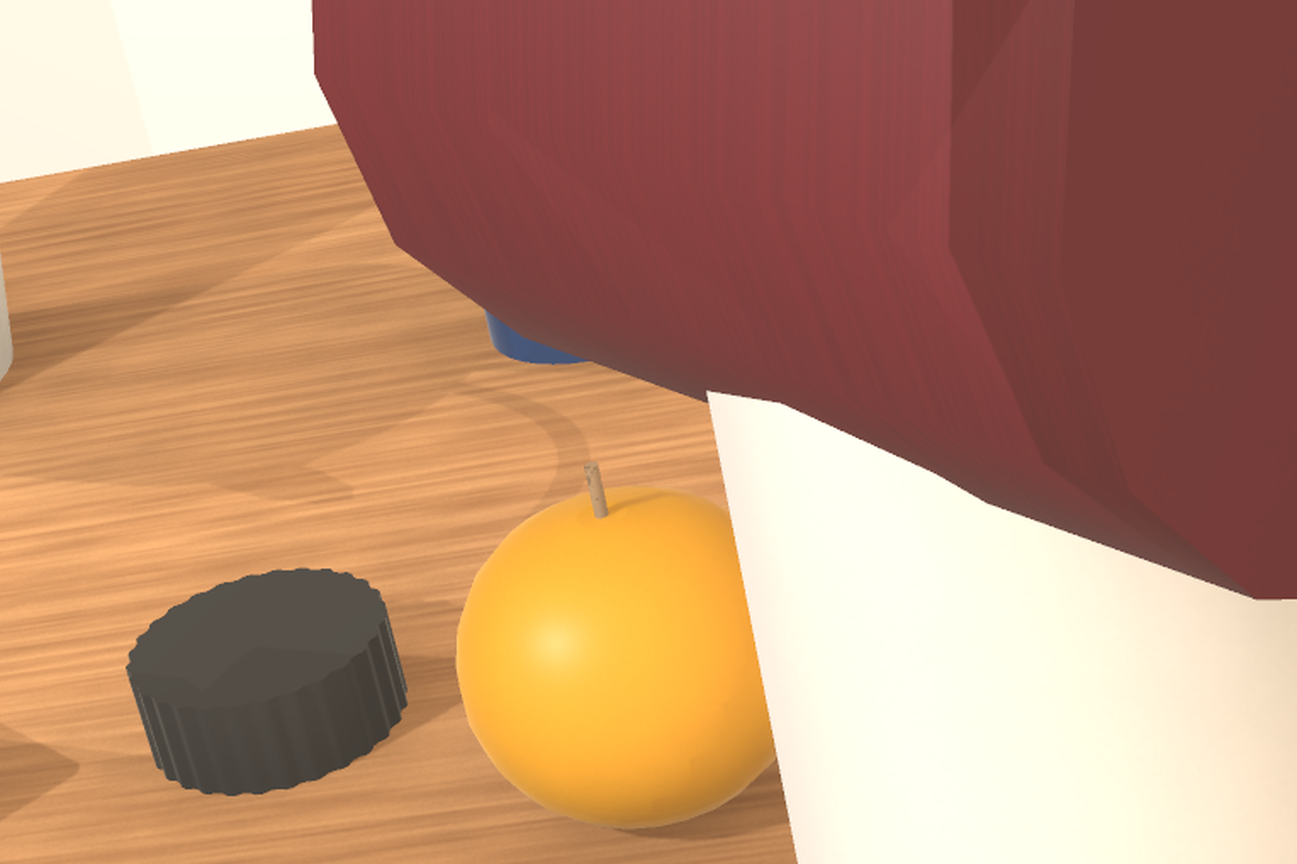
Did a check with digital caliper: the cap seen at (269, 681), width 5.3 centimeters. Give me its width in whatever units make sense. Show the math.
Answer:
Actual size = 5.3 cm (as stated)
Answer: 5.3 cm
